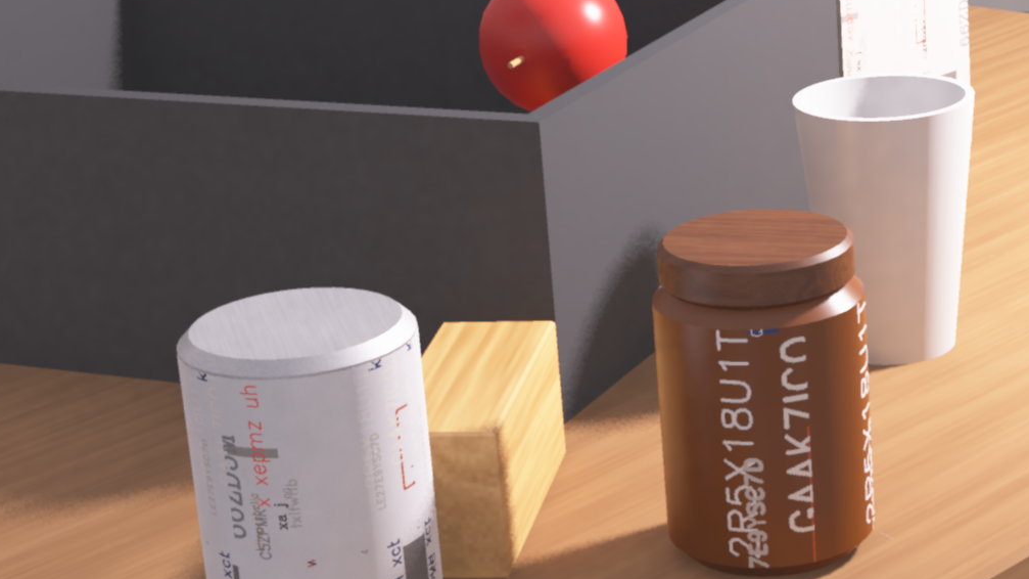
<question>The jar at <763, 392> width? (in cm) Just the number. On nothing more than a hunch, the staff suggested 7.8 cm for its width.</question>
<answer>6.9</answer>
